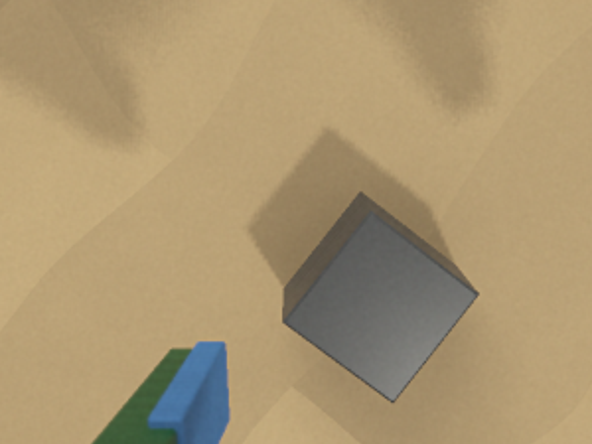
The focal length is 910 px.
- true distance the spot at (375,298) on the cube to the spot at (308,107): 52 mm
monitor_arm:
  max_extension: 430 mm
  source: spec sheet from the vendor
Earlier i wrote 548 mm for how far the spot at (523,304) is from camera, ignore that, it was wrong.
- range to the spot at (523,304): 230 mm
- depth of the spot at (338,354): 200 mm
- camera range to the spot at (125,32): 218 mm
